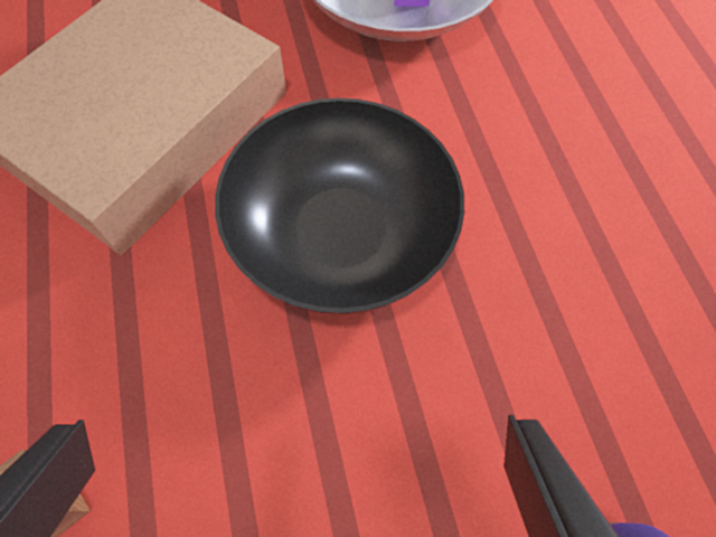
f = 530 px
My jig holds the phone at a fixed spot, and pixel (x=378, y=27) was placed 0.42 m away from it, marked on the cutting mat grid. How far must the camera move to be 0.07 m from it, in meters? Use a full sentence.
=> That would be 0.35 m.
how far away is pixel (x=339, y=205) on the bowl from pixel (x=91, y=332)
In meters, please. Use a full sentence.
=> Measured in 3D, the distance from pixel (x=339, y=205) on the bowl to pixel (x=91, y=332) is 0.194 m.
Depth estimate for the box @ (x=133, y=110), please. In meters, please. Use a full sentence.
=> The range from the camera to the box @ (x=133, y=110) is 0.374 m.
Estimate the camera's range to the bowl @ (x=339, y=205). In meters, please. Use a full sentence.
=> The camera depth at the bowl @ (x=339, y=205) is 0.4 m.
